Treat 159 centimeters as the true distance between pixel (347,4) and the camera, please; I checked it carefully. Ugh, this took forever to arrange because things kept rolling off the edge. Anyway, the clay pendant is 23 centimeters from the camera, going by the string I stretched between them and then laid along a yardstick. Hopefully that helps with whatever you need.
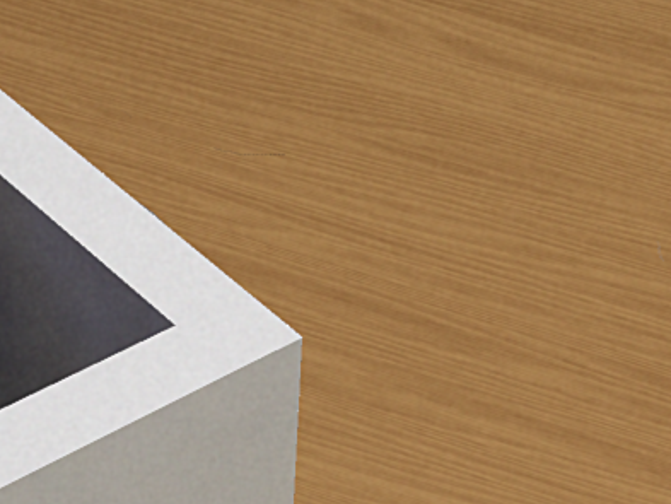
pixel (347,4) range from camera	159 centimeters
